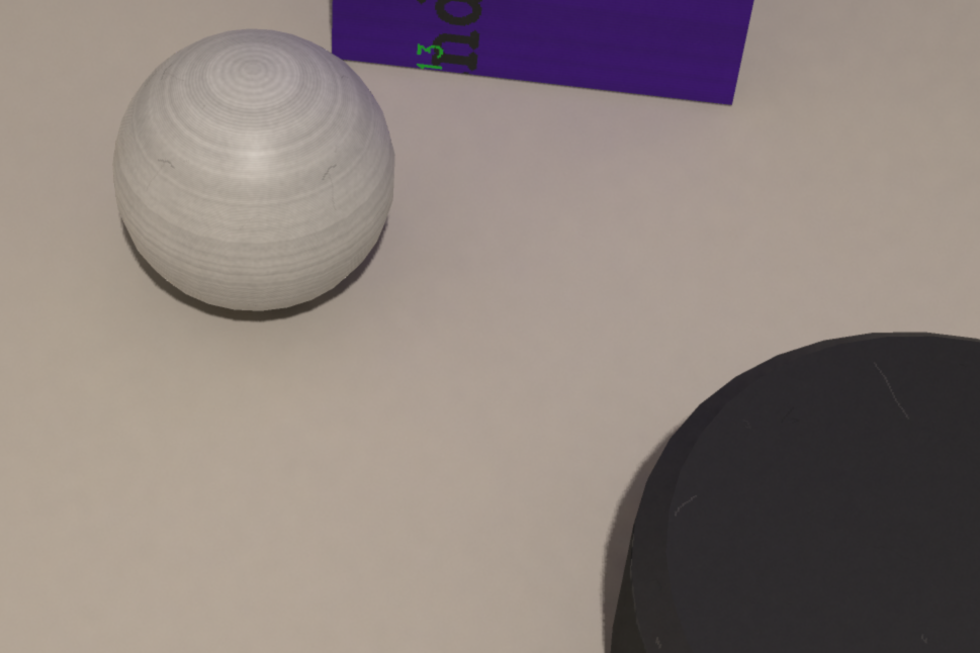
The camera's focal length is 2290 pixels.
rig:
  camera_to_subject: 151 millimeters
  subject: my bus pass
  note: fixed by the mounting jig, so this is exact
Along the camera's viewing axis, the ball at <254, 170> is 327 millimeters out.
